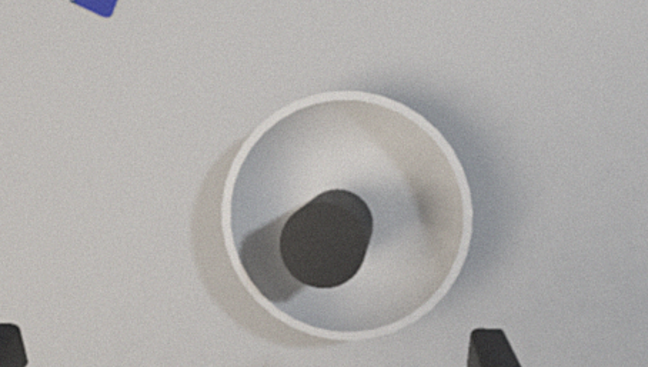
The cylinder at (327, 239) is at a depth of 0.2 m.
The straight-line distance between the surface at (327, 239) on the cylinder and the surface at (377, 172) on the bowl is 0.05 m.
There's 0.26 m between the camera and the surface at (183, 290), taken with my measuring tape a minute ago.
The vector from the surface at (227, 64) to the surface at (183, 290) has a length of 0.09 m.
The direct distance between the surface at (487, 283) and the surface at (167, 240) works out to 0.13 m.
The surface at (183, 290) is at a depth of 0.26 m.
